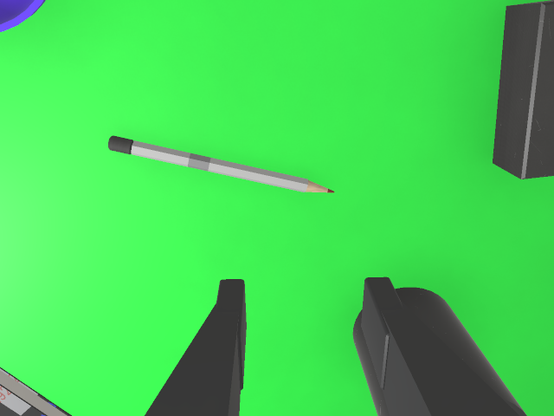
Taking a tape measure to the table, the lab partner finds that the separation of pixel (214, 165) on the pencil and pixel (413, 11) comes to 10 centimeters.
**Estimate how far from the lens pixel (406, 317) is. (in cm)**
8.4 cm.

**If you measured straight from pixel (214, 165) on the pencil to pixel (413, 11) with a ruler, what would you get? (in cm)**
10 cm.

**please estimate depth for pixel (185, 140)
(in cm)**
19.2 cm.

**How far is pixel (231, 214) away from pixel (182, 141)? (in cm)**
4 cm.

